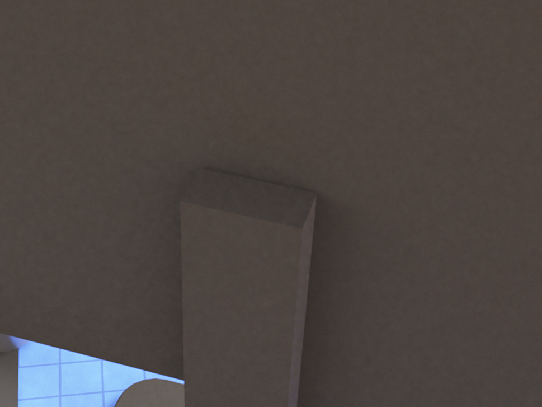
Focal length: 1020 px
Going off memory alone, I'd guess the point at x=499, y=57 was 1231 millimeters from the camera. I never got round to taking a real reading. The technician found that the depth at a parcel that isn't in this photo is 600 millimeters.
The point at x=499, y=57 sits 386 millimeters from the camera.
